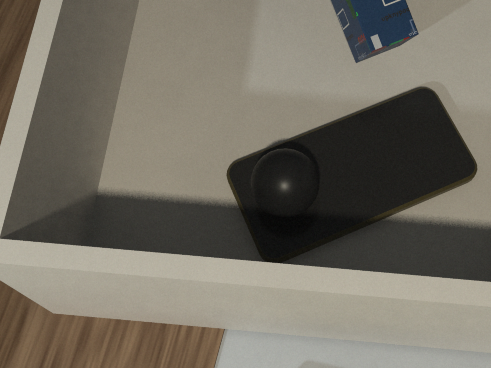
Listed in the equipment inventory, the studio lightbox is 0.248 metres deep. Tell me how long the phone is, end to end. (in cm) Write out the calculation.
Distance from the camera ~ 47.7 cm
Endpoints: (244, 218), (455, 127)
Size in the image = sqrt((455 - 244)**2 + (218 - 127)**2) = 230 px
Focal length ~ 720 px
Real size = distance from the camera * size in the image / focal length = 47.7 * 230 / 720 = 15.2 cm
